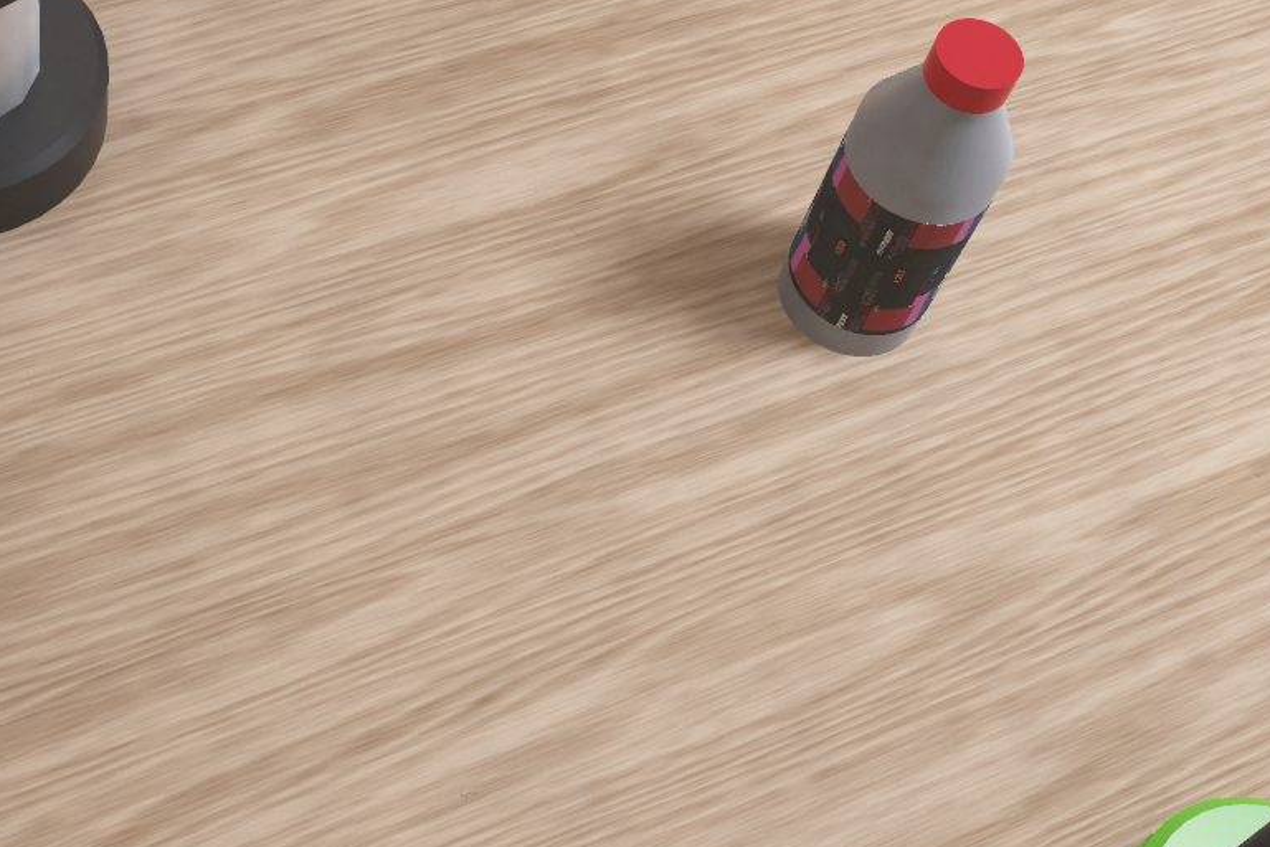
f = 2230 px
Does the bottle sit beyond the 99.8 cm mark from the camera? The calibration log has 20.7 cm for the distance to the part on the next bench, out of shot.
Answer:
no
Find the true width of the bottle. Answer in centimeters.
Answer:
5.4
